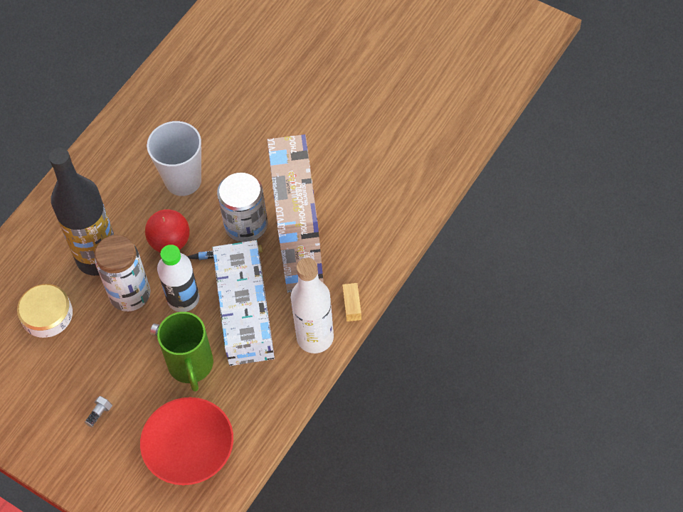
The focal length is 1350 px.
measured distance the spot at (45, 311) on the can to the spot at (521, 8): 1.03 m.
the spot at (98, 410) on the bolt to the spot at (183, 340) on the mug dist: 0.18 m.
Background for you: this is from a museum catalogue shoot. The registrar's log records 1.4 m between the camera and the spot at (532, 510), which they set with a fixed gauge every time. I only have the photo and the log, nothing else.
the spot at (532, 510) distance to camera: 1.4 m.
